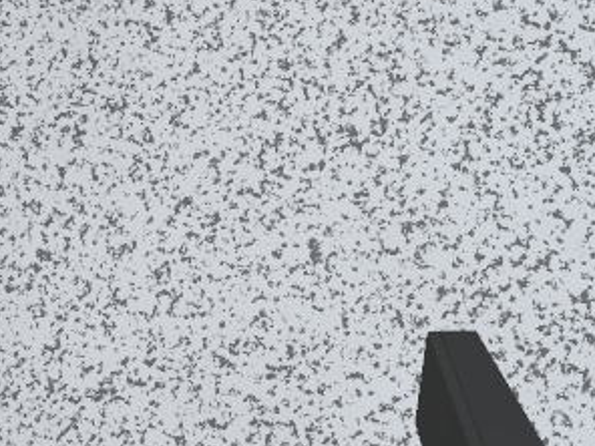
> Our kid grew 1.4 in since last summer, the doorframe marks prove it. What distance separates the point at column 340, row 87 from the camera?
Measured from the camera, the point at column 340, row 87 is 10 in away.
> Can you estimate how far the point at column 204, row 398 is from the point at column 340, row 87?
Taking depth into account, the point at column 340, row 87 and the point at column 204, row 398 are 4.2 in apart.
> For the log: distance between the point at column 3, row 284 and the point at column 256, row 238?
A string stretched from the point at column 3, row 284 to the point at column 256, row 238 would measure 3.4 in.
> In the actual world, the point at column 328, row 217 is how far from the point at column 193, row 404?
The distance from the point at column 328, row 217 to the point at column 193, row 404 is 2.8 in.
